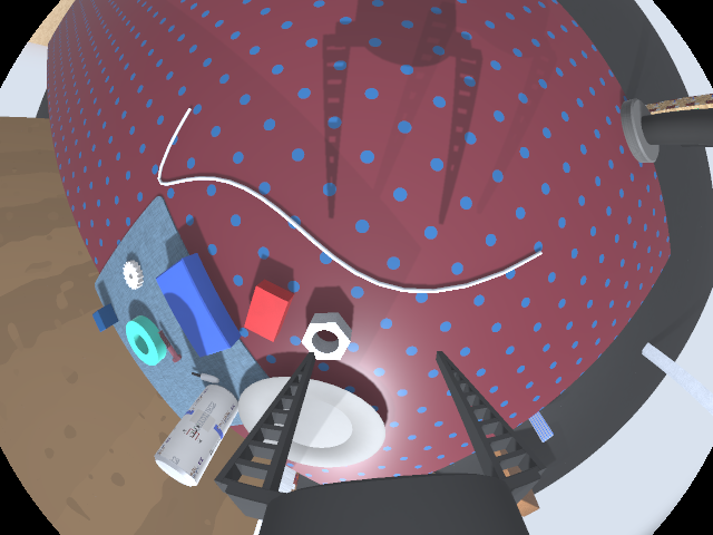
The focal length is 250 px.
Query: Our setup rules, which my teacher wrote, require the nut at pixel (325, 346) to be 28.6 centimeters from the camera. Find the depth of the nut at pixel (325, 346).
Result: about 22.6 centimeters
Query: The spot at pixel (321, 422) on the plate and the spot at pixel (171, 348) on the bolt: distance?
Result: about 21.3 centimeters
